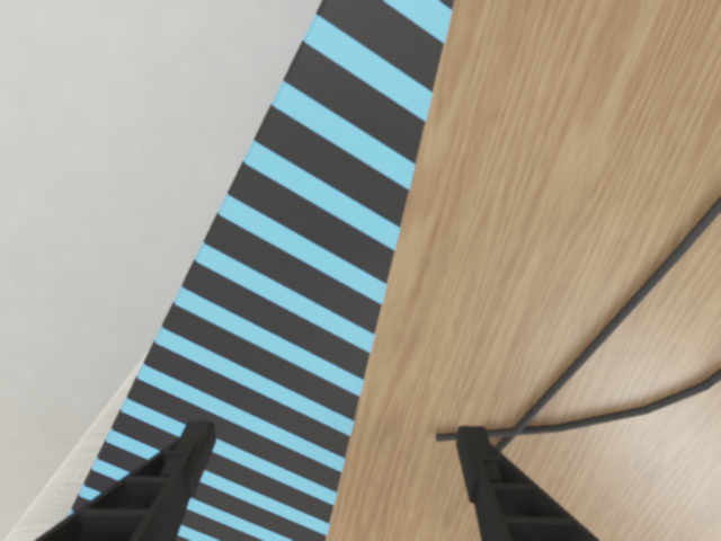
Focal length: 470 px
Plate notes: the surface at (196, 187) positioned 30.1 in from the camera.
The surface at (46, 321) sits 34.9 in from the camera.
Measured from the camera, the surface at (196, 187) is 30.1 in away.
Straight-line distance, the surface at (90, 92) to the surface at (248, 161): 27 in.
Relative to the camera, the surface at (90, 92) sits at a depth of 27.8 in.
